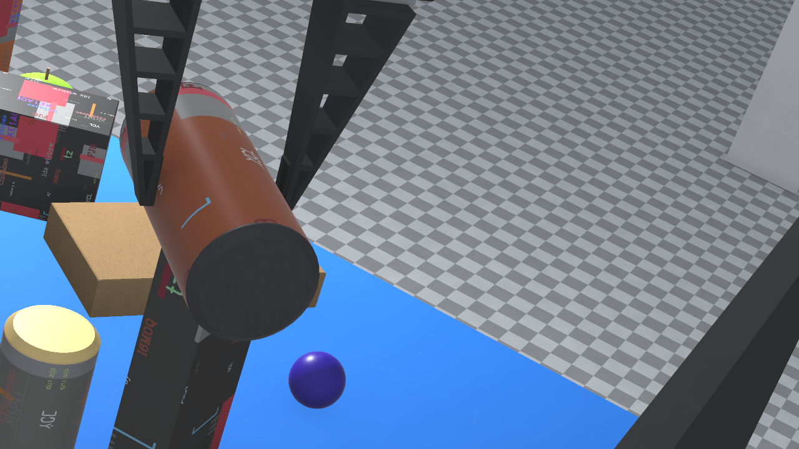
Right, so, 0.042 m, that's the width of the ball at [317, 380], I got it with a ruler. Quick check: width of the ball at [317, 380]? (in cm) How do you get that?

Actual size = 4.2 cm (your figure)
So the width is 4.2 cm.
